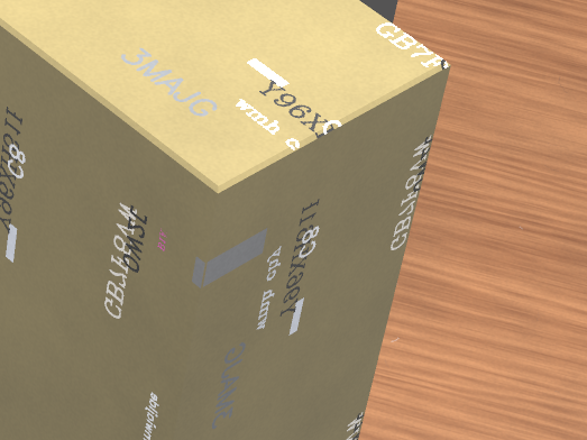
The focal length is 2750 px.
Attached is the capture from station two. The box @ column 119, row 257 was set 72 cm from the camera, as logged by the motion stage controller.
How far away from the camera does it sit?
That's 72 cm.
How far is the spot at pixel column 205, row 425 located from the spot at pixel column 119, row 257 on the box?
Straight line: 5.8 cm.
